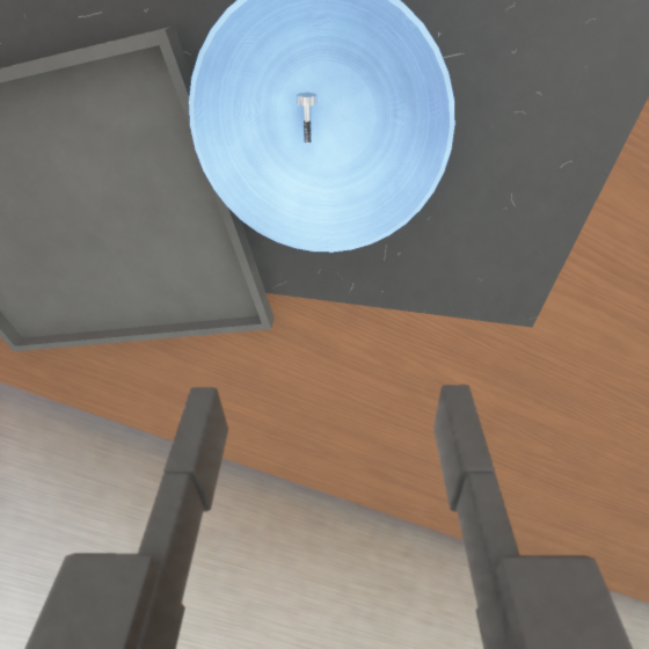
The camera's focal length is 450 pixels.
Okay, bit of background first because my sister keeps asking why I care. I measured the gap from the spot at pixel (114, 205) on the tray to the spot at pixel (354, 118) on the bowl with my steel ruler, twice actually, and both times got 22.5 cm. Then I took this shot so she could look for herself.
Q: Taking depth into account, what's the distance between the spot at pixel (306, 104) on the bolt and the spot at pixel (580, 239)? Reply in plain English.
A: It comes to 25.1 cm.
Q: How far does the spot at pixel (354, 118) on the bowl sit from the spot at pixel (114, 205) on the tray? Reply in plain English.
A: The stated value is 22.5 cm.
